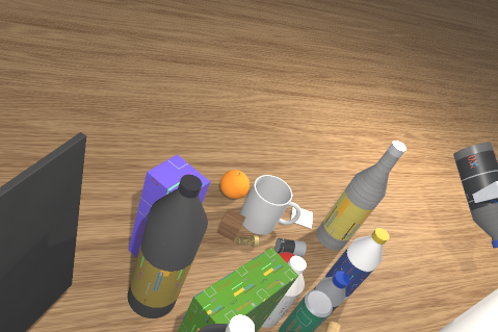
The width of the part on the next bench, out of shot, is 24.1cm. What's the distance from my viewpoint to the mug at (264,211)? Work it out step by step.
Physical span: about 11.5 cm
Edges: (244, 215), (291, 192)
Span in pixels = sqrt((291 - 244)^2 + (215 - 192)^2) = 52 px
Focal length: about 460 px
Distance = focal length * physical span / span in pixels = 460 * 11.5 / 52 = 101.7 cm
